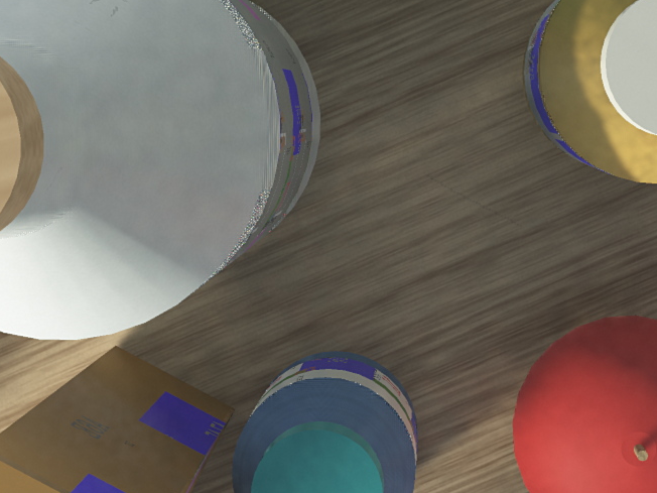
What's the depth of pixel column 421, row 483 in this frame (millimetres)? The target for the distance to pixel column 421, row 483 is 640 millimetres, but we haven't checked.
about 589 millimetres
